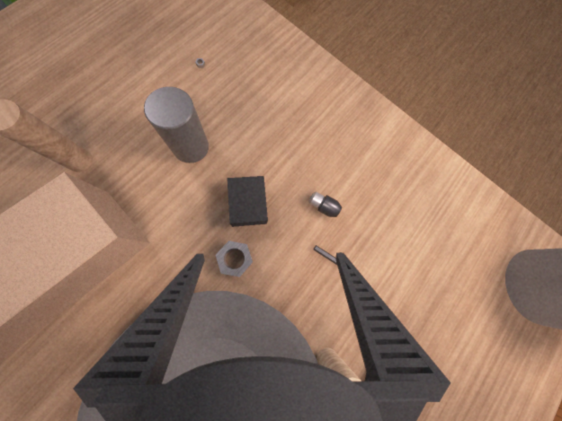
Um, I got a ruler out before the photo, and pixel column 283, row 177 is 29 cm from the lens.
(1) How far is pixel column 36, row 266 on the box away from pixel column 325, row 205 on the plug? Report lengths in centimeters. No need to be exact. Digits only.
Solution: 25
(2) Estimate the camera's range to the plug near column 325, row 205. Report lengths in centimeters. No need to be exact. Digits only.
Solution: 27
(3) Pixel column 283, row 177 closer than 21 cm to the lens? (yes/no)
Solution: no
